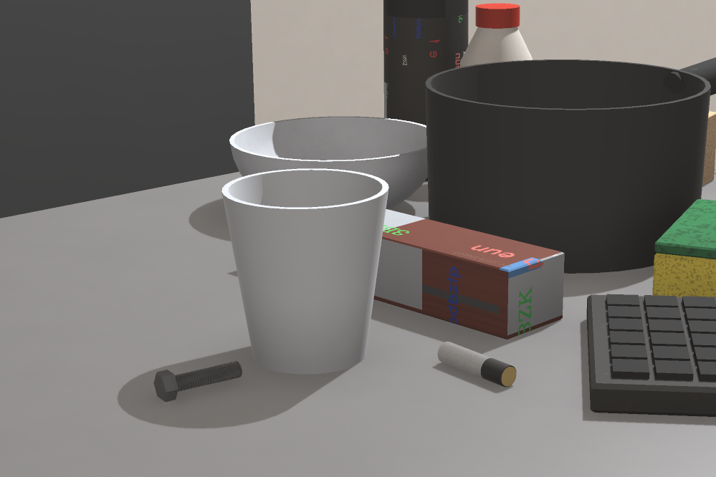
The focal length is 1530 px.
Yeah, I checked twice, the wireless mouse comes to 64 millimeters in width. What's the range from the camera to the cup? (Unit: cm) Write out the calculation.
Actual span ≈ 6.6 cm
Endpoints: (237, 271), (377, 271)
Span in the image = 377 − 237 = 140 px
Distance from the camera = focal length × actual span ÷ span in the image = 1530 × 6.6 ÷ 140 = 72.1 cm
